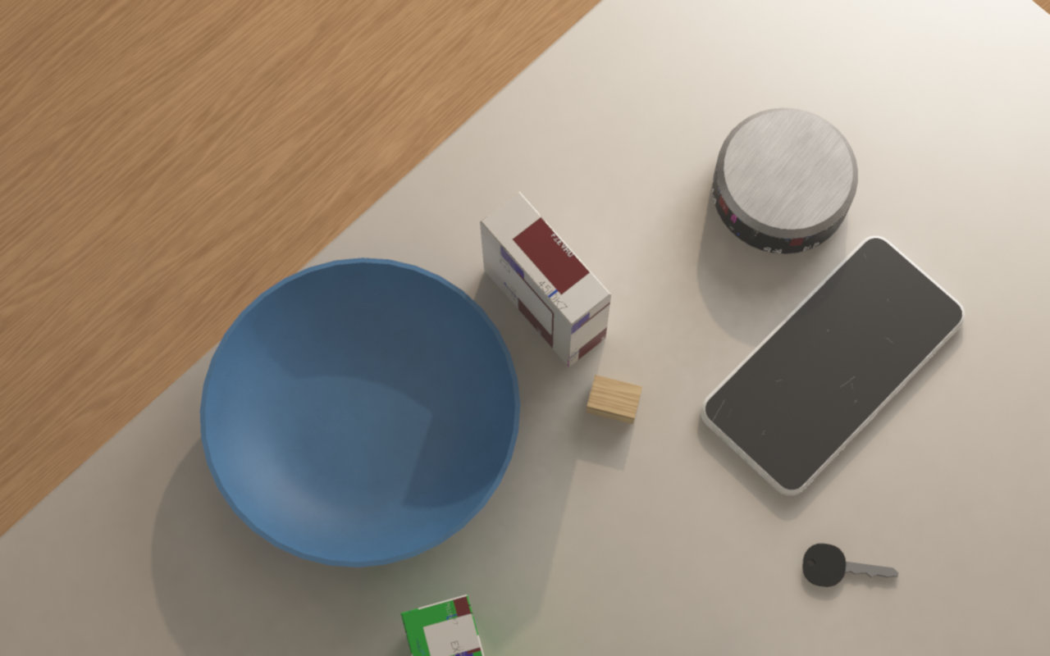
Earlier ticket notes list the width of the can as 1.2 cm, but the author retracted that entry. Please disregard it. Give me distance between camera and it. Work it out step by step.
Physical size ~ 8.3 cm
Endpoints: (719, 154), (849, 206)
Size in the image = sqrt((849 - 719)**2 + (206 - 154)**2) = 140 px
Focal length ~ 1690 px
Distance = focal length * physical size / size in the image = 1690 * 8.3 / 140 = 100.2 cm
